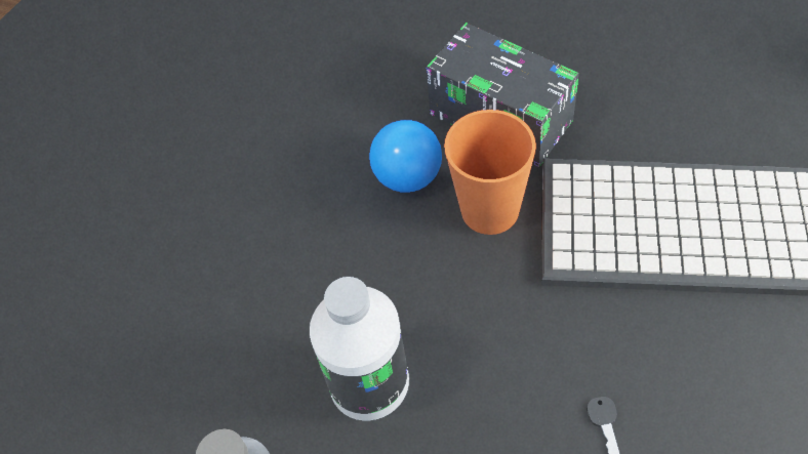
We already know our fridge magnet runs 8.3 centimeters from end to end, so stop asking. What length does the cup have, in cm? around 11.4 centimeters
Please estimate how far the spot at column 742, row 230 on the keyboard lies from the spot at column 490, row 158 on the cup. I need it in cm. Somewhere around 23.6 centimeters.
